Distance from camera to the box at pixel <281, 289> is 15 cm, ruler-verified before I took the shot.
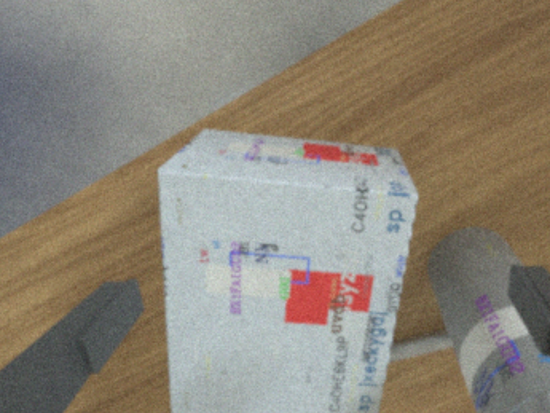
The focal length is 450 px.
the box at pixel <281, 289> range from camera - 15 cm
